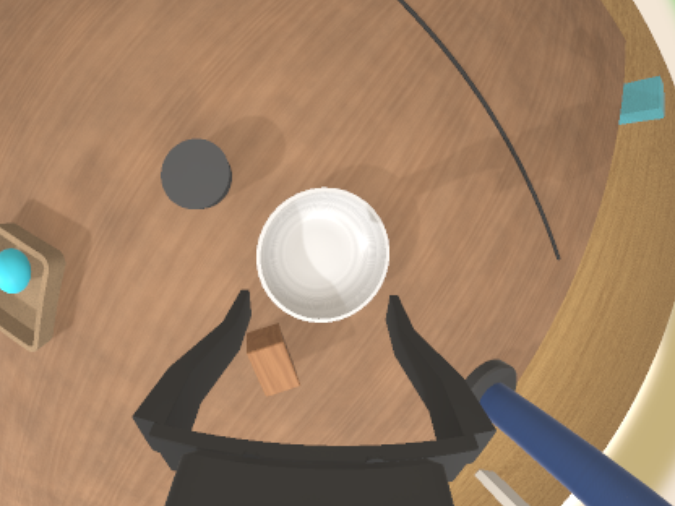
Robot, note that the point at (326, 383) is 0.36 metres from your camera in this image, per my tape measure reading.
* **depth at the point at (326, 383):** 0.36 metres
